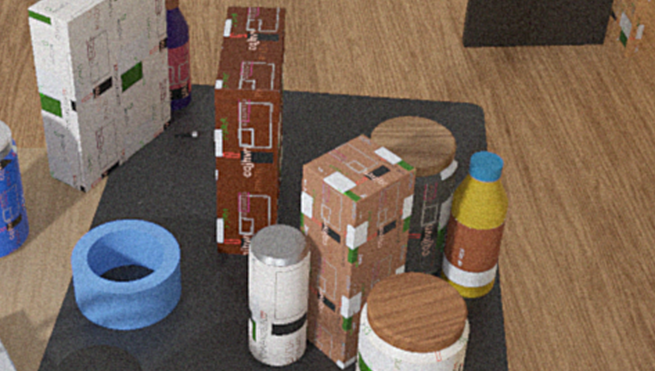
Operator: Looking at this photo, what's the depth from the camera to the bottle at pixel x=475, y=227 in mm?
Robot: About 1035 millimetres
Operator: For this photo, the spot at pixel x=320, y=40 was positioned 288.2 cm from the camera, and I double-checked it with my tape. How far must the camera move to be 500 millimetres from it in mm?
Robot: 2382 millimetres
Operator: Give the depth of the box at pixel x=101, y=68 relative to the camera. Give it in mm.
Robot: About 1127 millimetres
